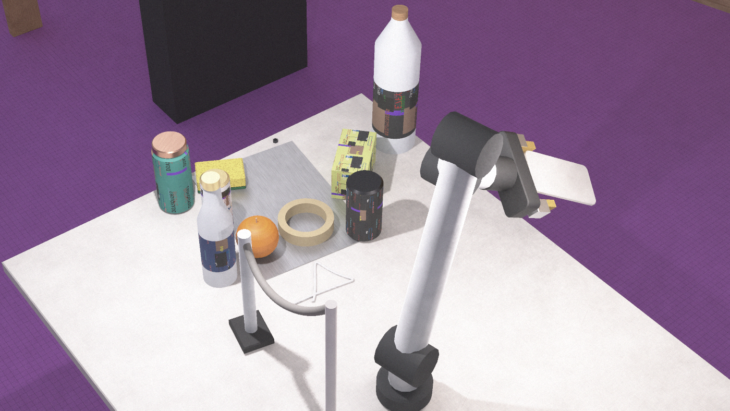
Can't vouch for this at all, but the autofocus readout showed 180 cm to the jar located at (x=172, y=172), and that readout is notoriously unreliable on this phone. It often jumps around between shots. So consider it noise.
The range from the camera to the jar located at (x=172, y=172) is 196 cm.
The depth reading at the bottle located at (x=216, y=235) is 182 cm.
